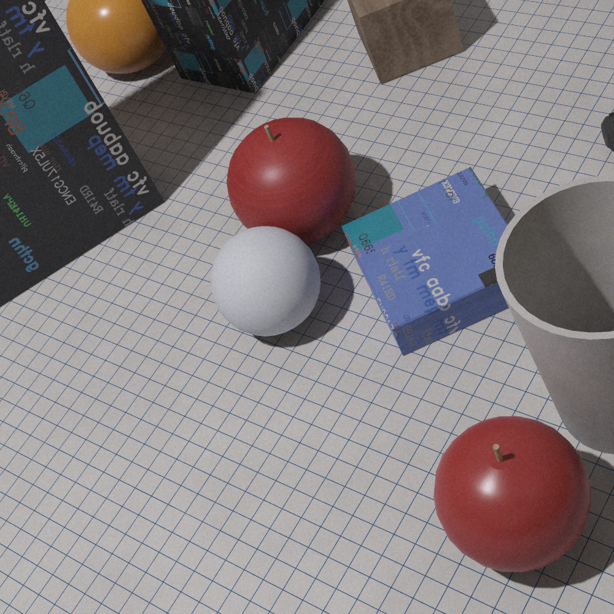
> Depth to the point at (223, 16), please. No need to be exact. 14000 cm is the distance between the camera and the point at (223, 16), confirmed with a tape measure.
It looks closer to 65 cm, so I'd double-check that 14000 cm.
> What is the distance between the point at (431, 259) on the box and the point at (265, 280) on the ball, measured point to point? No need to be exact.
Approximately 8 cm
